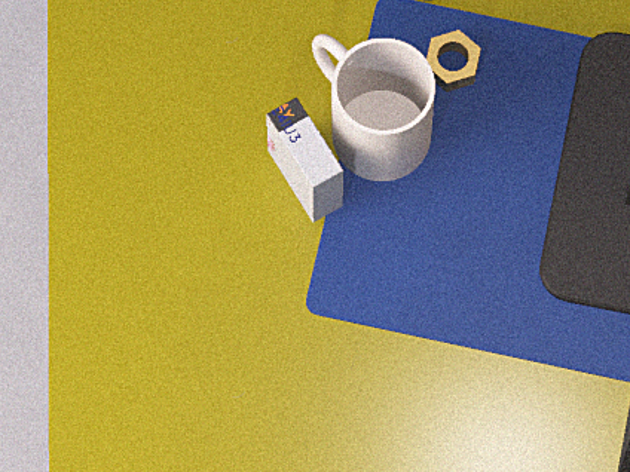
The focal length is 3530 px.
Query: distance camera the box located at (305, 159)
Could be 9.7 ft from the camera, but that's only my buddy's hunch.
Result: The range from the camera to the box located at (305, 159) is 8.5 ft.
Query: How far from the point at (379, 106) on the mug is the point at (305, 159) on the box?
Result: The 3D distance between the point at (305, 159) on the box and the point at (379, 106) on the mug comes to 0.4 ft.
